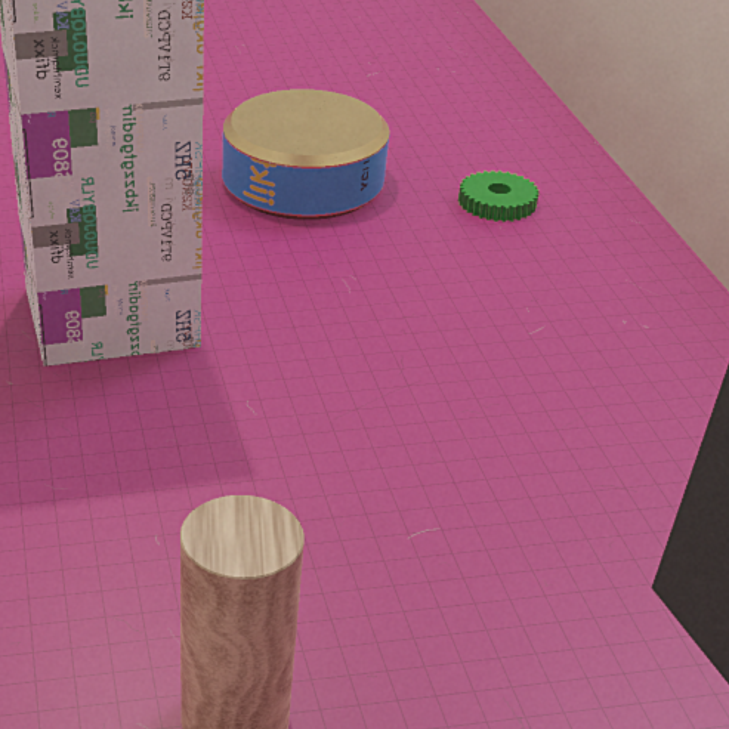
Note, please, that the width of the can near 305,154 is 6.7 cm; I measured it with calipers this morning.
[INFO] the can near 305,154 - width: 6.7 cm
